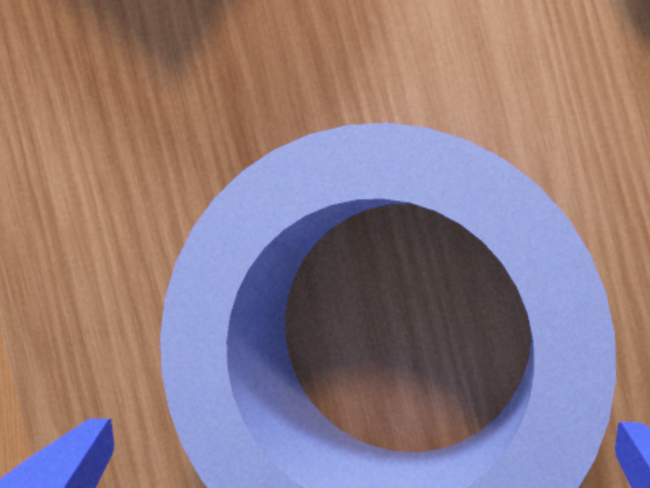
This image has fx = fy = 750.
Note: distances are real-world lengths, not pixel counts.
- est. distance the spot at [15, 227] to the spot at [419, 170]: 15 cm
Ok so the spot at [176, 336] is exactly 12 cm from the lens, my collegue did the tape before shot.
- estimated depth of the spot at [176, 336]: 12 cm
